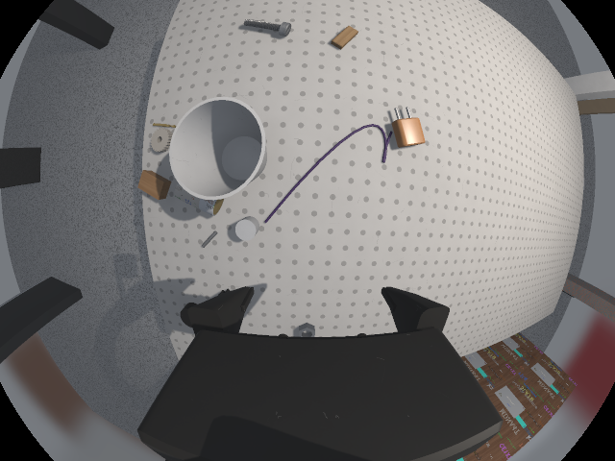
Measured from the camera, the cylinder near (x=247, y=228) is 25.5 centimeters away.
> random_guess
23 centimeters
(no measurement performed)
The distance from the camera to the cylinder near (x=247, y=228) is 25.5 centimeters.
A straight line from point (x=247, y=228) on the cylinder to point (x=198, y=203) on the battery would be 7 centimeters long.
